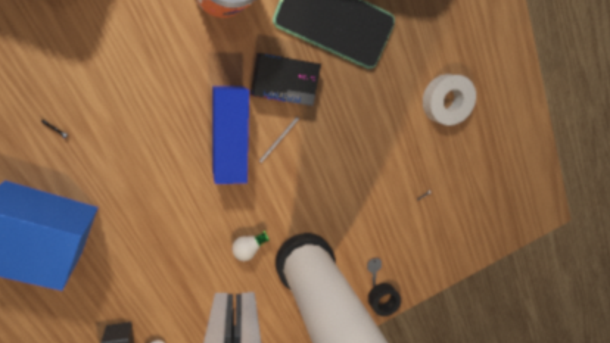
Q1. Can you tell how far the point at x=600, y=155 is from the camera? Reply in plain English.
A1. In camera coordinates, the point at x=600, y=155 has a depth of 1651 mm.

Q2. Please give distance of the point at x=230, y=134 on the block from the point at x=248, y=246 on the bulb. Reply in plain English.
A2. The point at x=230, y=134 on the block and the point at x=248, y=246 on the bulb are 165 mm apart.

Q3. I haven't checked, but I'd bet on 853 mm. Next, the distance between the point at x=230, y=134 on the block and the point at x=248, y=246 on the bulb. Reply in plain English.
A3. As the crow flies, the point at x=230, y=134 on the block to the point at x=248, y=246 on the bulb is 165 mm.

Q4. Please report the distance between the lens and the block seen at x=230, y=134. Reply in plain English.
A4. The block seen at x=230, y=134 is at a depth of 424 mm.

